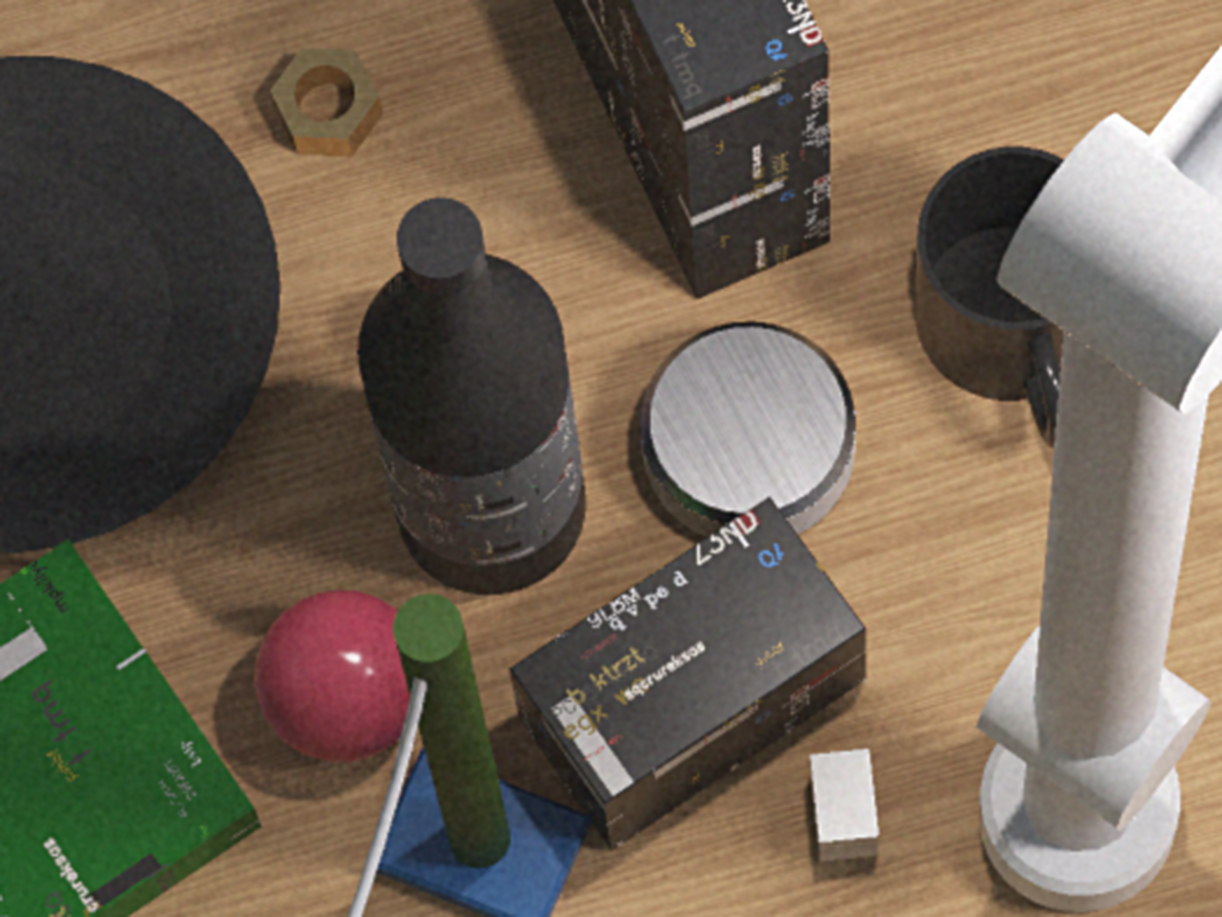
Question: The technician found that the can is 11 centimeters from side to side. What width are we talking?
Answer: No need to estimate: it's 11 centimeters.

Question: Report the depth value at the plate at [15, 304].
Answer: The depth is 294 centimeters.

